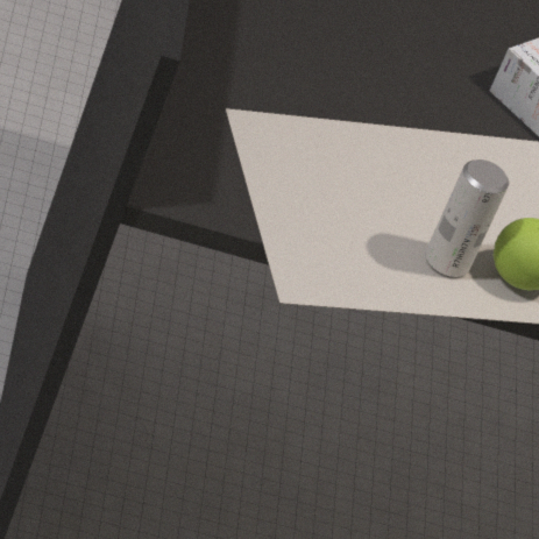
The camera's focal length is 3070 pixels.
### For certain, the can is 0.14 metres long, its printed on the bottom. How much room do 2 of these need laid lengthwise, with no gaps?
That would be 0.28 metres.

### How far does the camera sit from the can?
Depth: 3.37 metres.

